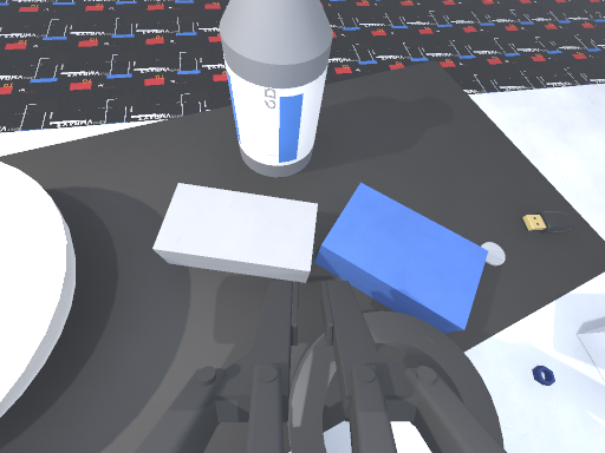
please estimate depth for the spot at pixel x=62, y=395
14.9 cm.
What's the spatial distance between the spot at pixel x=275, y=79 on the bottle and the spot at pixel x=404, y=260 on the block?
12.6 cm.
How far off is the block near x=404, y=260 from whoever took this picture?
16.4 cm.
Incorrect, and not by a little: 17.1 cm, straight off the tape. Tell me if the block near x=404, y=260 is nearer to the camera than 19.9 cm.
Yes.
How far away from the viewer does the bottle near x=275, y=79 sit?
15.1 cm.
